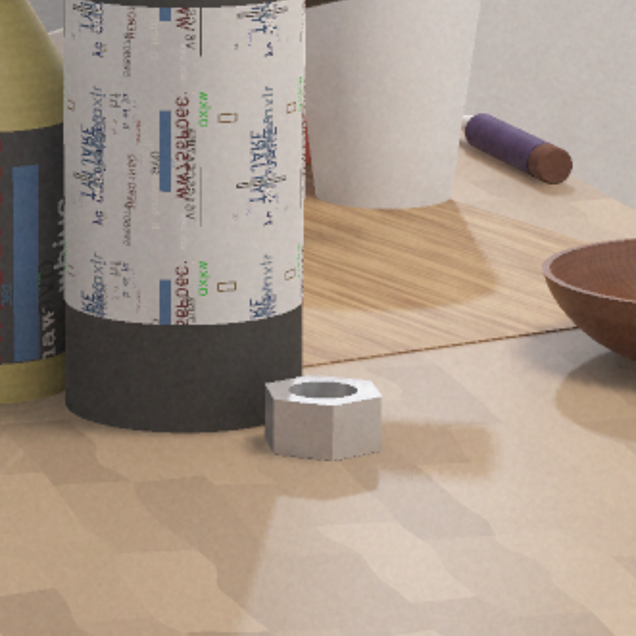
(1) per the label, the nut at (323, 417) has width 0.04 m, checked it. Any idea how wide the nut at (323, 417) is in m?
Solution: From what you told me, 0.04 m.
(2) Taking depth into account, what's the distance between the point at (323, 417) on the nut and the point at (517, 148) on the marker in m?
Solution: 0.51 m
